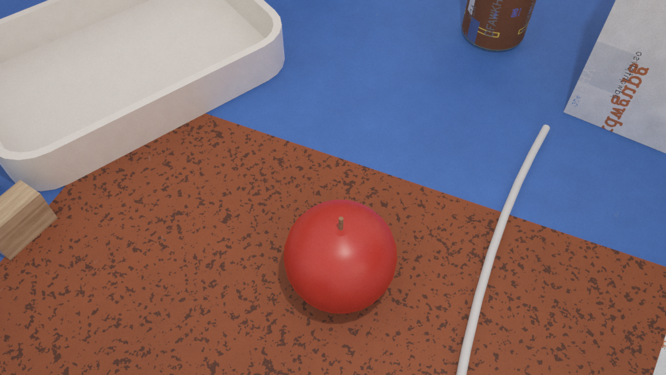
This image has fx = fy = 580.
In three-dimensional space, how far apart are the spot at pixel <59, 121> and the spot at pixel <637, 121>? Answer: 42.5 cm
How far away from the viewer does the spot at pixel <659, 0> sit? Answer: 34.9 cm
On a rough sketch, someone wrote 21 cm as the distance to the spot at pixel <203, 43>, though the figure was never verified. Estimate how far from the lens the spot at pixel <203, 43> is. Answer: 48.7 cm
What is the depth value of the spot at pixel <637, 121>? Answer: 41.6 cm
